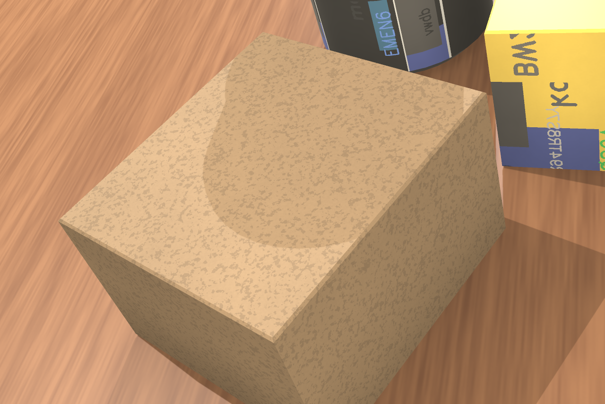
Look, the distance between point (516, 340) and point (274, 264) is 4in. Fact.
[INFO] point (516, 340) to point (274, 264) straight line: 4in
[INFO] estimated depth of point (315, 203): 11in
